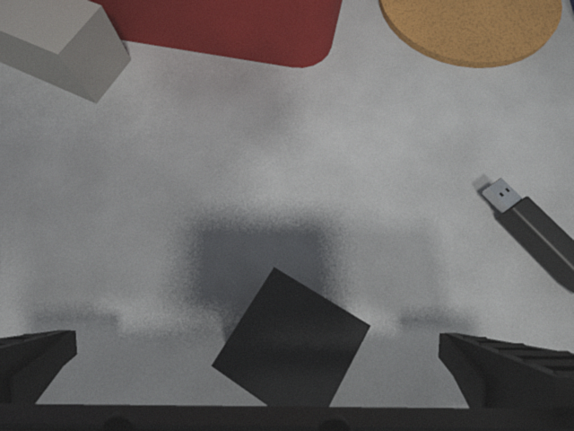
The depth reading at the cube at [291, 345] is 0.112 meters.
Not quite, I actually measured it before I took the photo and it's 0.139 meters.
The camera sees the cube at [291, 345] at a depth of 0.139 meters.
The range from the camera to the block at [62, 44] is 0.199 meters.
